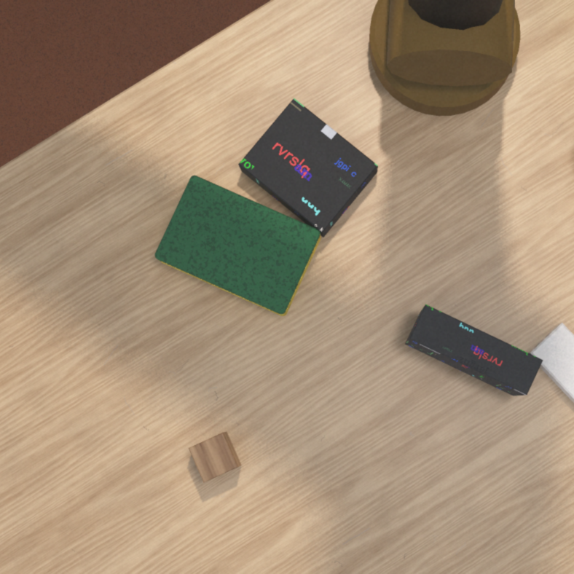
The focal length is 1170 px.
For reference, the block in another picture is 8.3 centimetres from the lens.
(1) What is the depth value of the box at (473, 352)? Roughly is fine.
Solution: 83 centimetres
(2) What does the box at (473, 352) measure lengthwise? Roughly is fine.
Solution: 9 centimetres
